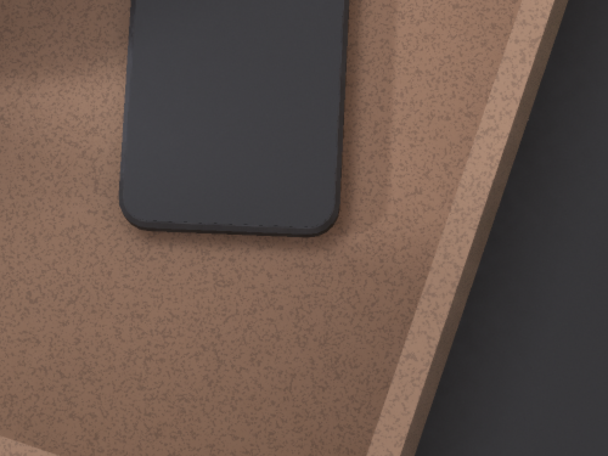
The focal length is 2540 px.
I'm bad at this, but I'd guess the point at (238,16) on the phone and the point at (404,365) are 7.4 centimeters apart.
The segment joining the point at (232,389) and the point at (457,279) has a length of 13.6 centimeters.
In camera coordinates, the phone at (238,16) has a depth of 81.8 centimeters.
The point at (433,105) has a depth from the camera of 81.9 centimeters.
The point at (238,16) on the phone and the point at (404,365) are 17.8 centimeters apart.
